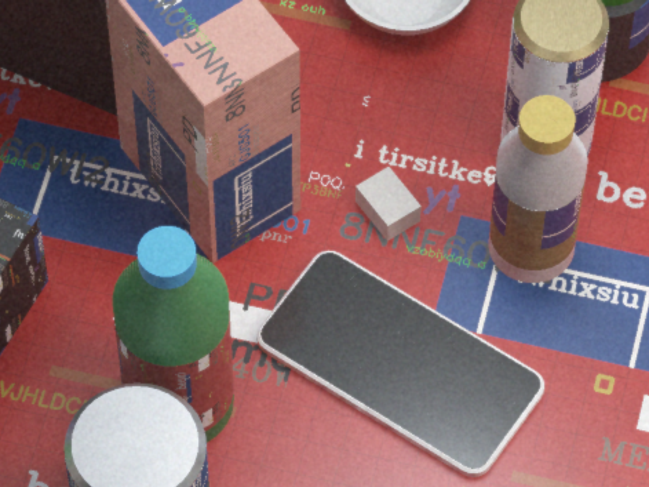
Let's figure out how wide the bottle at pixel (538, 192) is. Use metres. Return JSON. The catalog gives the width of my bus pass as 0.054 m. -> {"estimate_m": 0.05}
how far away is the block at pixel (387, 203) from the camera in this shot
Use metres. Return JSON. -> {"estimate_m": 1.81}
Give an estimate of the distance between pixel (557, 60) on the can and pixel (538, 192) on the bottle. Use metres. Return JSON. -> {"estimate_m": 0.07}
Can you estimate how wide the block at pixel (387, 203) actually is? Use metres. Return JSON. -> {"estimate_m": 0.04}
